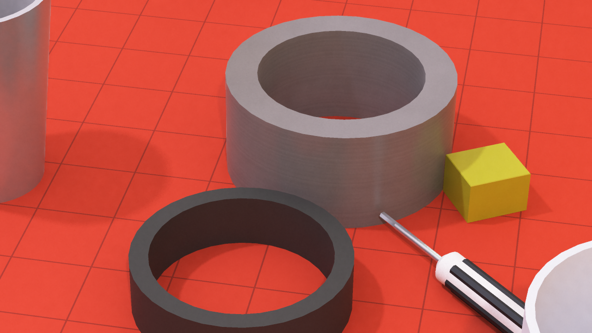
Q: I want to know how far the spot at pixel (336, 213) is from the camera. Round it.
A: 70 cm
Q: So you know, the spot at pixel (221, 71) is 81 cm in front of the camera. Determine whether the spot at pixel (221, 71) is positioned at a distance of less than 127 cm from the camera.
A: yes
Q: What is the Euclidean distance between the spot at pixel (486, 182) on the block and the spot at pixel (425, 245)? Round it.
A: 4 cm
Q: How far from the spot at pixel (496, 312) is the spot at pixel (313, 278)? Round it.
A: 8 cm
